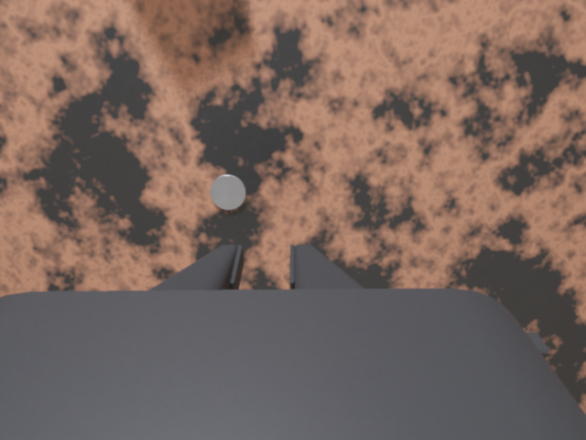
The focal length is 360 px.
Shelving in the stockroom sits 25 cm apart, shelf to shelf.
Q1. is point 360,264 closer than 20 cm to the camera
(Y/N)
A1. N

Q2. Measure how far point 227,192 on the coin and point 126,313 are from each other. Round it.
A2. Around 17 cm

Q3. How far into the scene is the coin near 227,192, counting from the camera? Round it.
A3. Around 23 cm

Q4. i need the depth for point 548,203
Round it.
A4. Around 24 cm

